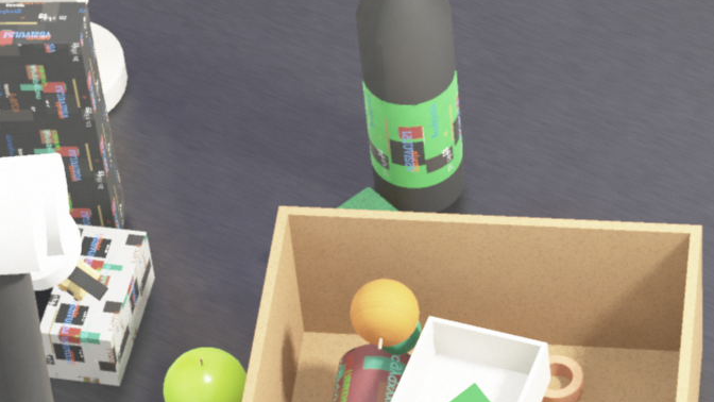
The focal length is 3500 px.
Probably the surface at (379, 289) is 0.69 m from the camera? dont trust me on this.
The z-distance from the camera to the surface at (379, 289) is 3.08 m.
